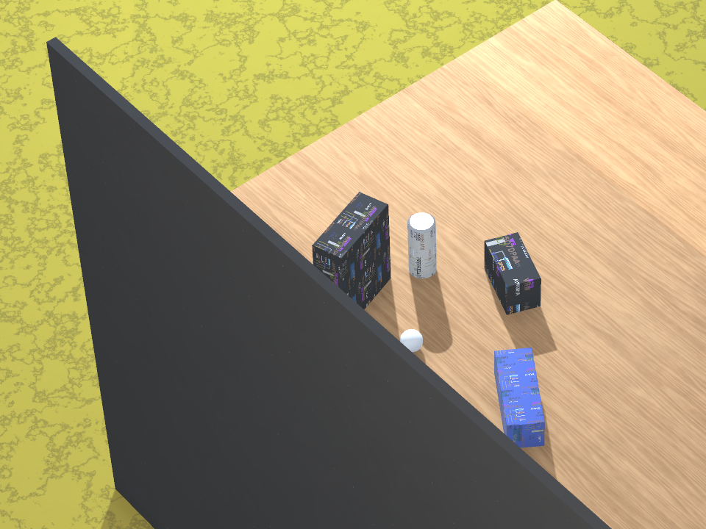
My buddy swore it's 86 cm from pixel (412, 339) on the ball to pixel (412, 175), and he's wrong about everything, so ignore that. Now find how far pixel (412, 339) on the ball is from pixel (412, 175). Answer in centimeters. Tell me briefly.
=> approx 47 centimeters
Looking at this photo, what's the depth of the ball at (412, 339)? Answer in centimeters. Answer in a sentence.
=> It's 516 centimeters away.
